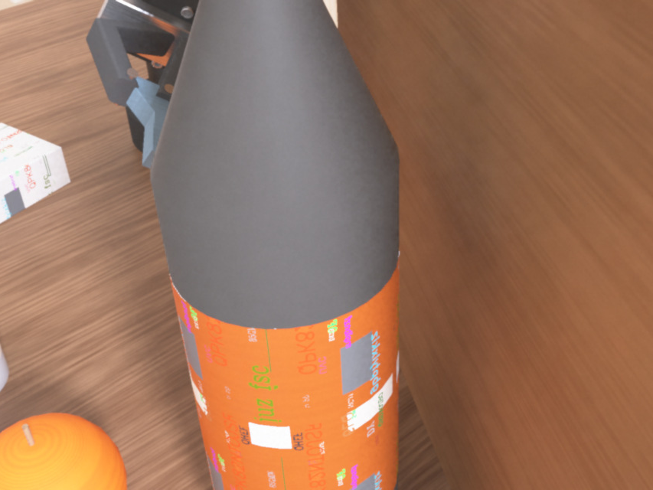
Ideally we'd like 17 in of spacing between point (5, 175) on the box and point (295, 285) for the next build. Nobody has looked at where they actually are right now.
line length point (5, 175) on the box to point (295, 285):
15.1 in
